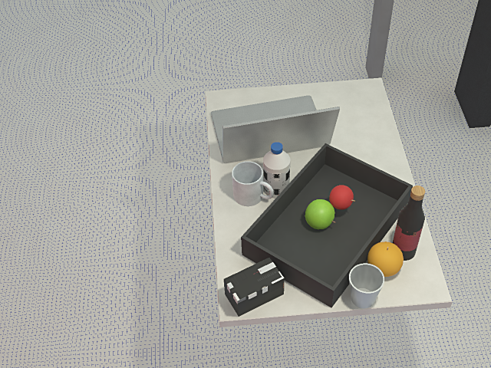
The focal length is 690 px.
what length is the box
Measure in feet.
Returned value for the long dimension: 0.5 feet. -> 0.5
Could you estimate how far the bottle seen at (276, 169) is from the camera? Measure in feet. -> 6.5
